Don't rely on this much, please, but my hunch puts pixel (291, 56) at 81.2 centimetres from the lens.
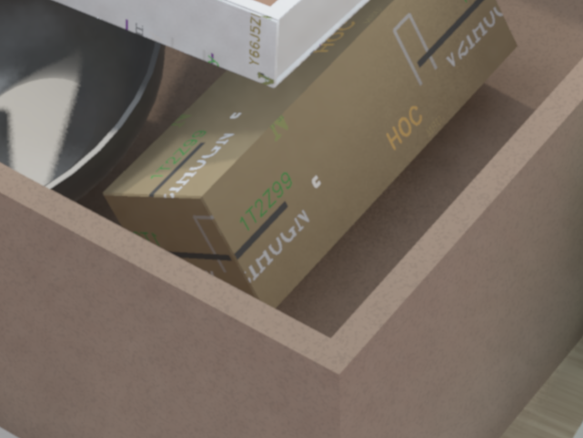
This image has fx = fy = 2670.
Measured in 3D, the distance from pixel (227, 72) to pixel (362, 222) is 9.6 centimetres.
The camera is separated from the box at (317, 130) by 120.3 centimetres.
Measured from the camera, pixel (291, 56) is 116.8 centimetres away.
